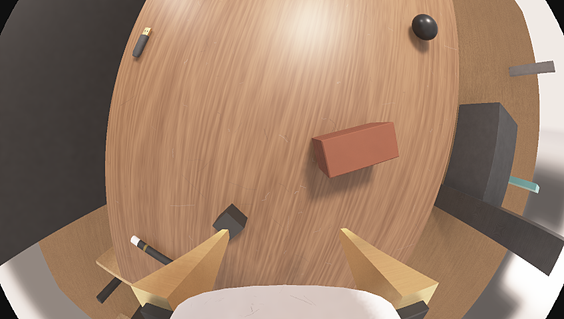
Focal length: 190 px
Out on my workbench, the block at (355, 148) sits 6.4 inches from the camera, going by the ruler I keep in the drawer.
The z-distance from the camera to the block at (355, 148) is 6.4 inches.
